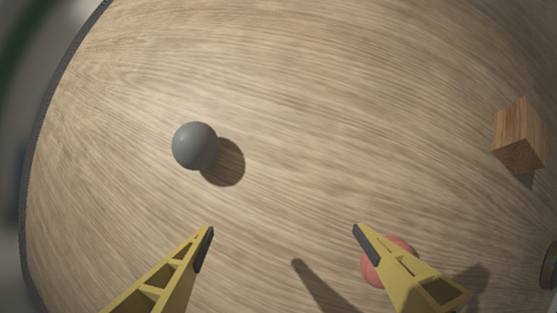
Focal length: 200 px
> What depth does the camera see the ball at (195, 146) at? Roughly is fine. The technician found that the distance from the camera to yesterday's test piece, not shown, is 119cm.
About 14cm from the camera.
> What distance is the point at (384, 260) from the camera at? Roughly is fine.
Close to 7cm.
